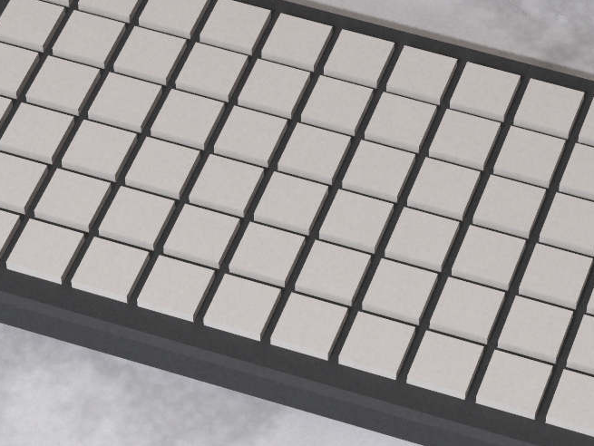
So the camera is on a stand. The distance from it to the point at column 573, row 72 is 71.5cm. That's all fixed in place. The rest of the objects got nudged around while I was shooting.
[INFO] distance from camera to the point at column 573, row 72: 71.5cm.
